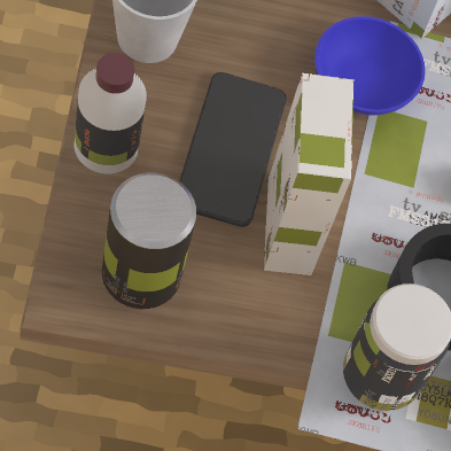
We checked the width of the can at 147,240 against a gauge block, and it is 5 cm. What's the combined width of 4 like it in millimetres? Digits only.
200
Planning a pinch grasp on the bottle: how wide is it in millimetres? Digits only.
42
